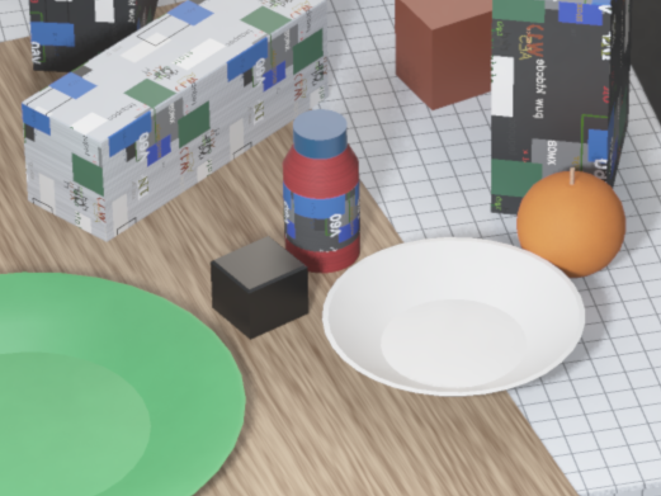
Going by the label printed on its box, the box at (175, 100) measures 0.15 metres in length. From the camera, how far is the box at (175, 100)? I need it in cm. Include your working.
Real size ≈ 15.0 cm (given)
Edge pixels: (28, 195), (325, 2)
Apparent size = √((325 - 28)² + (195 - 2)²) = 354 px
Focal length ≈ 4470 px
Distance from the camera = focal length × real size / apparent size = 4470 × 15.0 / 354 = 189.4 cm
